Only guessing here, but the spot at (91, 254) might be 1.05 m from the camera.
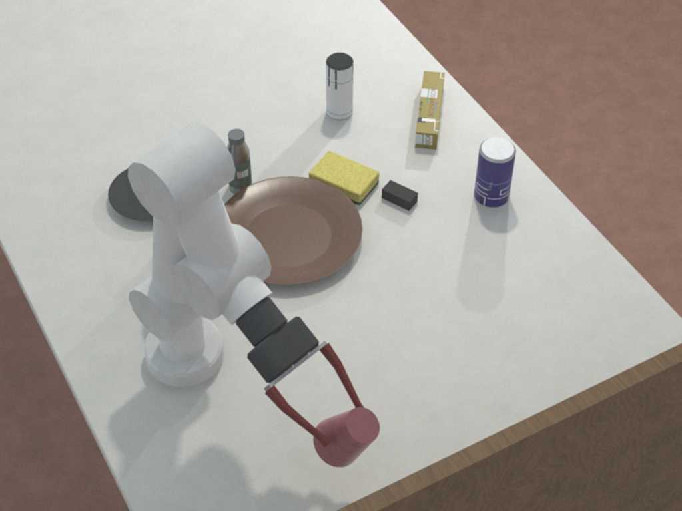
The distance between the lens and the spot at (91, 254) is 2.13 m.
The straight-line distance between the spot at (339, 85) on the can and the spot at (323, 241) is 0.34 m.
